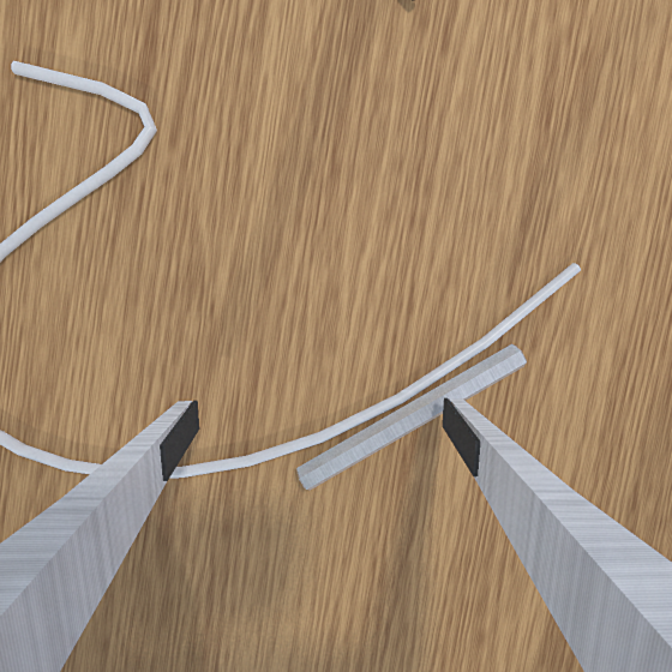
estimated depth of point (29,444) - 14.5 cm
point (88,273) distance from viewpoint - 14.2 cm
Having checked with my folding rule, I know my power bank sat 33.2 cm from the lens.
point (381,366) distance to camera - 15.1 cm
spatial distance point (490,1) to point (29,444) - 20.6 cm
